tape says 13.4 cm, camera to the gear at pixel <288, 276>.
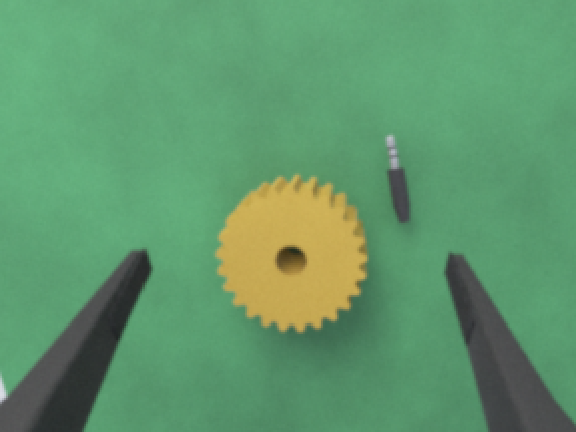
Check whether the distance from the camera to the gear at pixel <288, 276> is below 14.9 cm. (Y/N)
Y

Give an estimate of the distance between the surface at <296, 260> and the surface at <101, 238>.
I get 7 cm.

